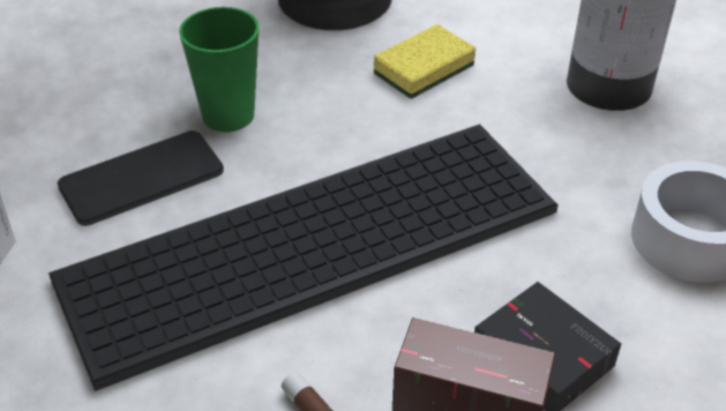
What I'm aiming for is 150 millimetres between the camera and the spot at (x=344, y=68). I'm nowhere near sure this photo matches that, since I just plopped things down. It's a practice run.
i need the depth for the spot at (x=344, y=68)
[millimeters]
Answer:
Around 1081 millimetres.
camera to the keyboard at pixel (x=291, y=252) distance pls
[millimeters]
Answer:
Around 860 millimetres.
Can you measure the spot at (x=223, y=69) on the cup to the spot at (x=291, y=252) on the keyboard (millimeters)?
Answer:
Around 198 millimetres.
